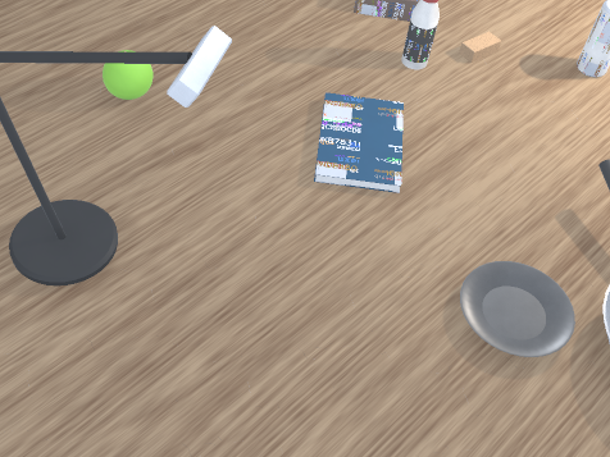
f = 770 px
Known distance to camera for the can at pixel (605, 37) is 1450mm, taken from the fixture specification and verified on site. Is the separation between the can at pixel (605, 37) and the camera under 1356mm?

nope

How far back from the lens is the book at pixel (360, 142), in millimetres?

1323

